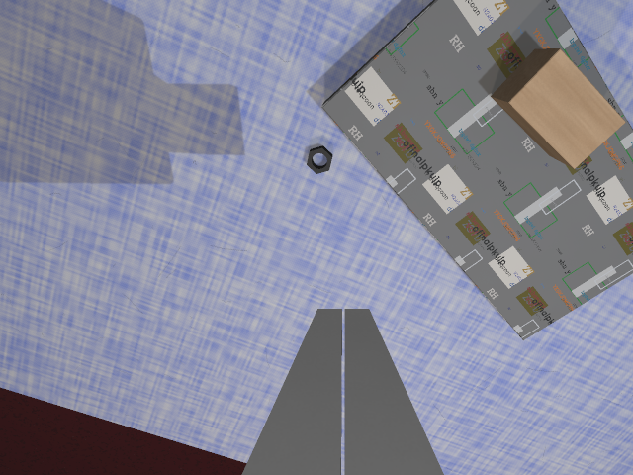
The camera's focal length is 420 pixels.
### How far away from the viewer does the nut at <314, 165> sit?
~28.9 cm

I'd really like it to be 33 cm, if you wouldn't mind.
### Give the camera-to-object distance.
~28.9 cm

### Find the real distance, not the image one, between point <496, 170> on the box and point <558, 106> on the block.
~5.6 cm

